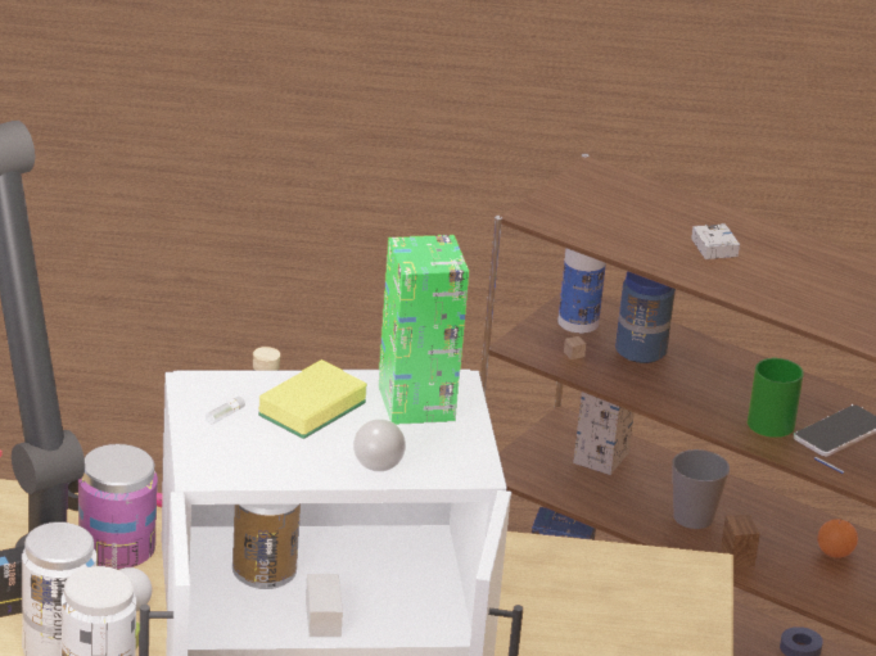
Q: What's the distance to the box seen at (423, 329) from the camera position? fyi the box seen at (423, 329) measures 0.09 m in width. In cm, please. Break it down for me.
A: Physical size = 9.0 cm (given)
Opposite edges: (383, 326), (463, 332)
Size in pixels = √((463 - 383)² + (332 - 326)²) = 80 px
Focal length ≈ 3120 px
Distance from the camera = focal length · physical size / size in pixels = 3120 · 9.0 / 80 = 351.0 cm
